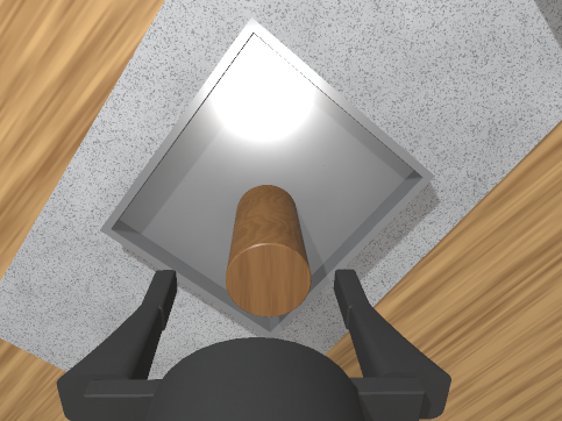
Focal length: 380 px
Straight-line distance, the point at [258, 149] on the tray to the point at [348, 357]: 18 cm.
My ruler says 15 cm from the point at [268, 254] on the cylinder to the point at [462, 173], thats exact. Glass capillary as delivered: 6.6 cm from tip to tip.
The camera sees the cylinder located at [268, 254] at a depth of 17 cm.
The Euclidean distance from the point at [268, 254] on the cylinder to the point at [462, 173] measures 15 cm.
